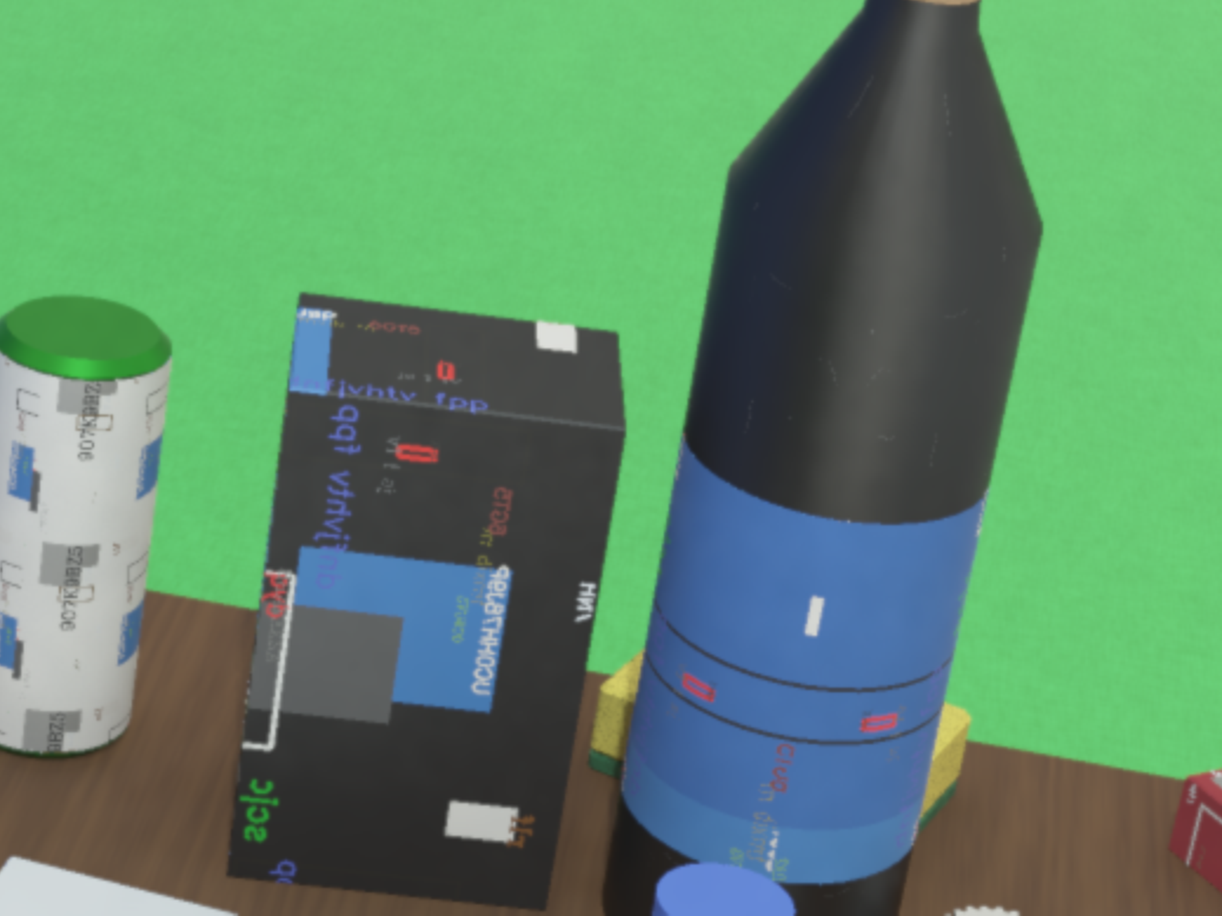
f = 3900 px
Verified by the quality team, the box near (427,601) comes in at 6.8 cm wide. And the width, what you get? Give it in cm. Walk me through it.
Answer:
Real size = 6.8 cm (from the question)
No estimate is needed, so the answer is 6.8 cm.
